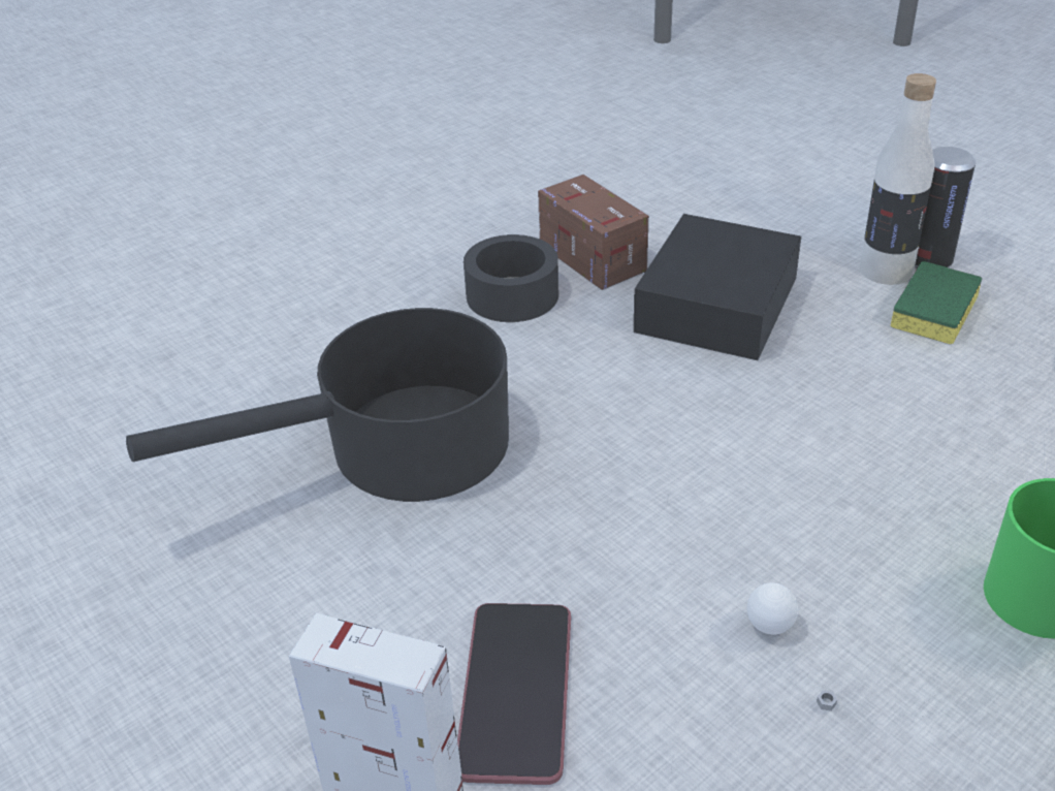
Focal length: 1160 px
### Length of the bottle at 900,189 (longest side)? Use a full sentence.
Along its longest axis, the bottle at 900,189 measures 236 millimeters.

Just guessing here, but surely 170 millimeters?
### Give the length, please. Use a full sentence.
The overall length of the bottle at 900,189 works out to 236 millimeters.

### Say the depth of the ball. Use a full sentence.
Along the camera's viewing axis, the ball is 897 millimeters out.

